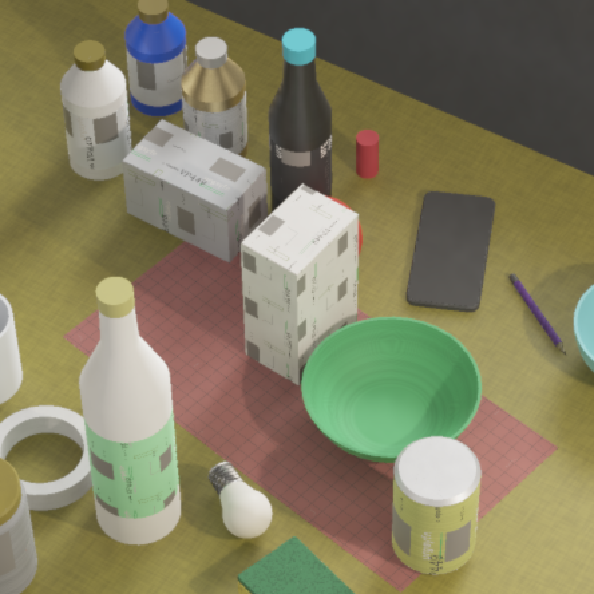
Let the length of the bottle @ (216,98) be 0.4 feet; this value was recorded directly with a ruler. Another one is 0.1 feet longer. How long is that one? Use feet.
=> 0.5 feet
